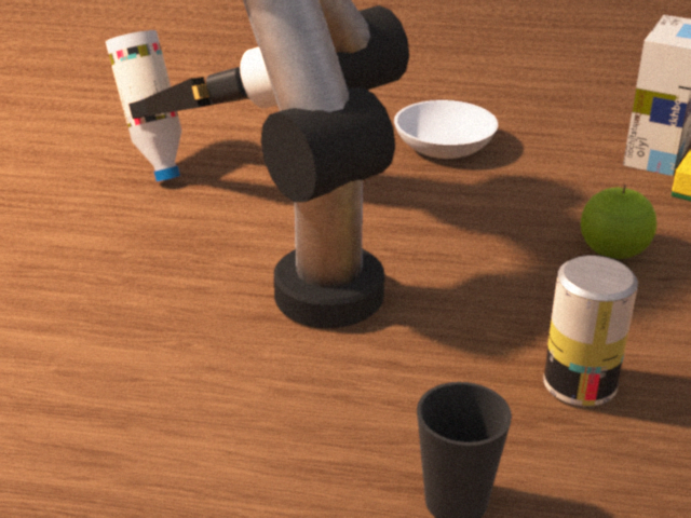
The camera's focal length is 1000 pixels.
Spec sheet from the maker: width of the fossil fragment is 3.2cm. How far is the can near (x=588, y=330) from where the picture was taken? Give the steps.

Physical size ~ 6.4 cm
Edge pixels: (551, 324), (626, 338)
Size in the image = sqrt((626 - 551)**2 + (338 - 324)**2) = 76 px
Depth = focal length * physical size / size in the image = 1000 * 6.4 / 76 = 84.2 cm
